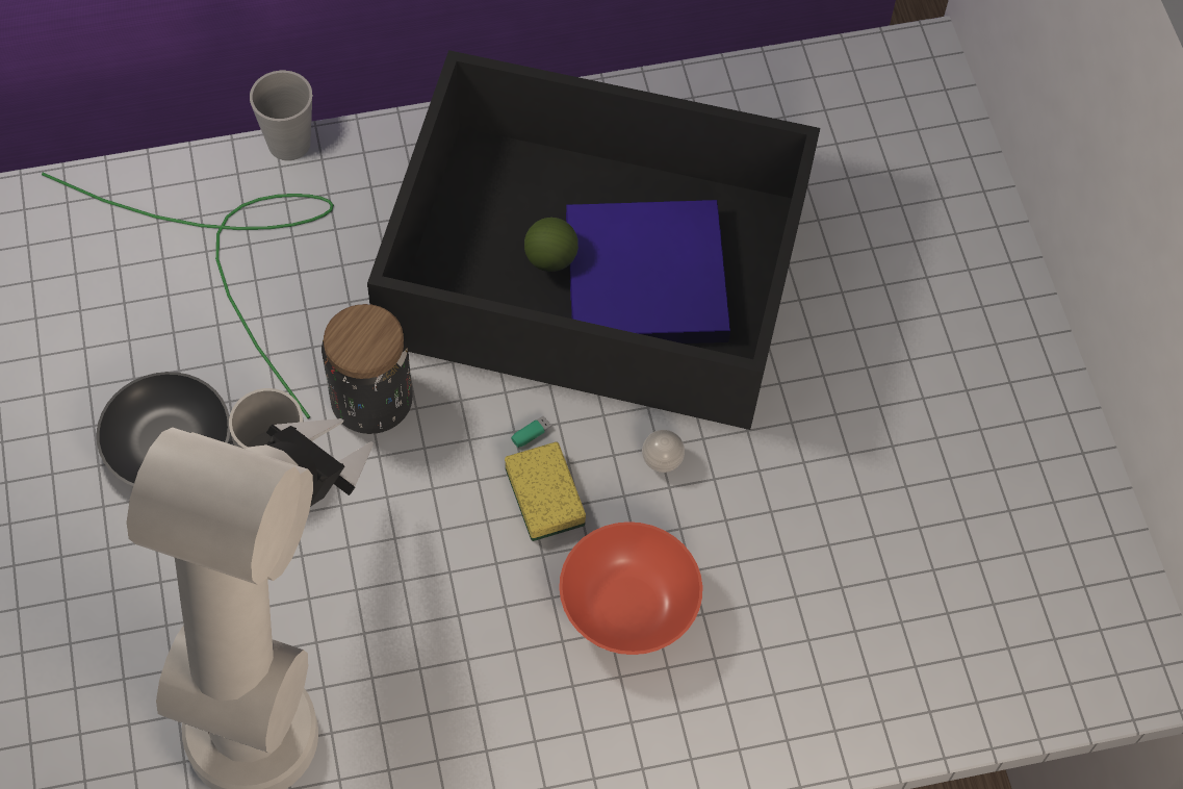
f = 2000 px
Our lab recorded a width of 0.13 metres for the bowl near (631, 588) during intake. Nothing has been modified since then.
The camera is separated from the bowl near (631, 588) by 1.85 metres.
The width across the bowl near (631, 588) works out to 0.13 metres.
